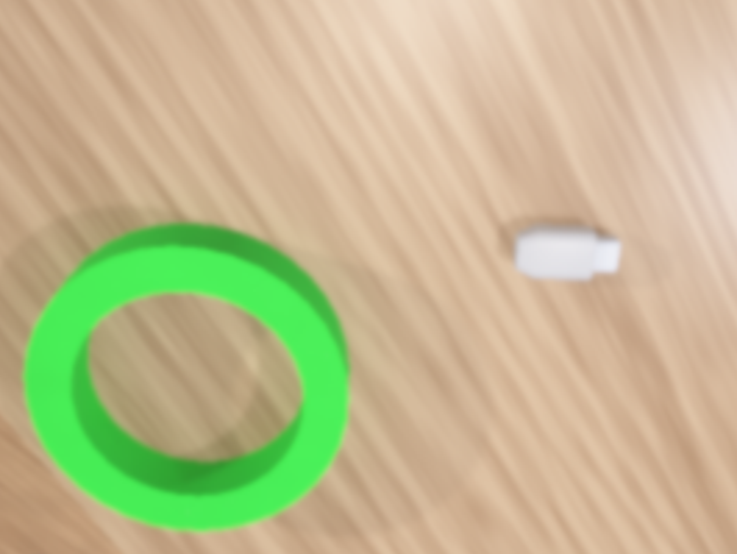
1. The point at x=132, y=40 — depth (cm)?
32.4 cm
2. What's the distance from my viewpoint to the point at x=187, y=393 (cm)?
36.6 cm
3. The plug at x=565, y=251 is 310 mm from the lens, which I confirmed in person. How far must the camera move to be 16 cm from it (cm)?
15 cm
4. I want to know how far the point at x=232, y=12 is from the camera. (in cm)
29.8 cm
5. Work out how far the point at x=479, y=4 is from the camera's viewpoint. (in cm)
29.6 cm
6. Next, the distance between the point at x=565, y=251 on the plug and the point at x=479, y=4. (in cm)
7.5 cm
